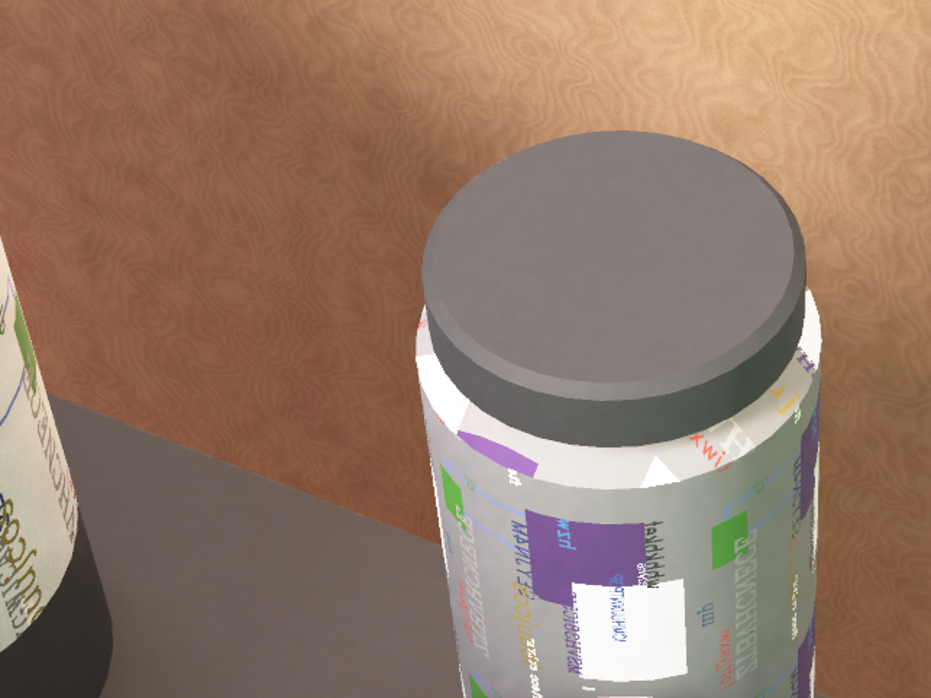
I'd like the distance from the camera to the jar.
Approximately 17.3 in

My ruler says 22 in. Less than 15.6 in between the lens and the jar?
Nope

